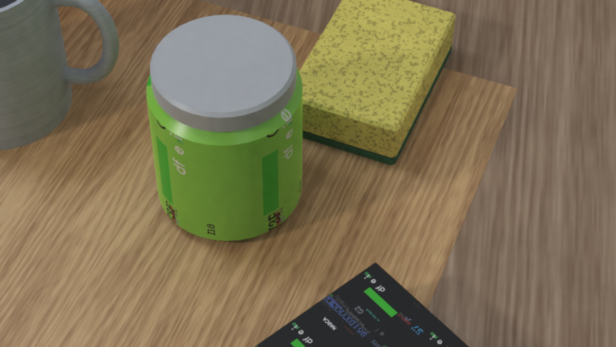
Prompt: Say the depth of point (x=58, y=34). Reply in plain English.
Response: Point (x=58, y=34) sits 809 mm from the camera.

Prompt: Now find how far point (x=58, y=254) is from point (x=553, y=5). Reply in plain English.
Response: The direct distance between point (x=553, y=5) and point (x=58, y=254) works out to 383 mm.

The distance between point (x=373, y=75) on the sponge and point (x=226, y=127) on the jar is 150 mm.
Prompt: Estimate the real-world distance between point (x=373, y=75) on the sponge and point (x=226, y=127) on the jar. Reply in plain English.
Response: The direct distance between point (x=373, y=75) on the sponge and point (x=226, y=127) on the jar works out to 150 mm.

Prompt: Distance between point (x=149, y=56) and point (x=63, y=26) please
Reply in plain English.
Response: Straight-line distance, point (x=149, y=56) to point (x=63, y=26): 67 mm.

